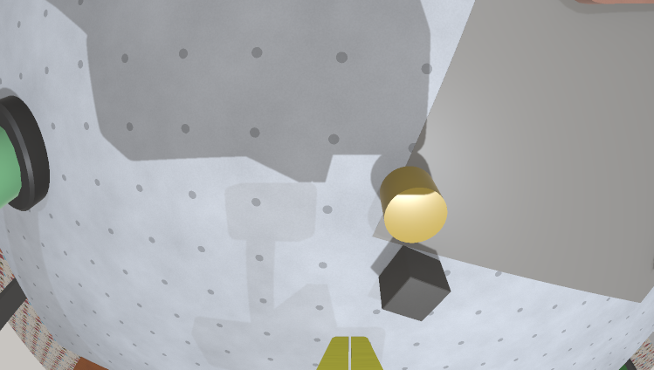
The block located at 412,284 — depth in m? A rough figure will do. Approximately 0.14 meters.
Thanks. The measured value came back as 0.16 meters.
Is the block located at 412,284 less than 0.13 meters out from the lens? Nope.
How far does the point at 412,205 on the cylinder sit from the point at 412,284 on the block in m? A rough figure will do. Approximately 0.05 meters.
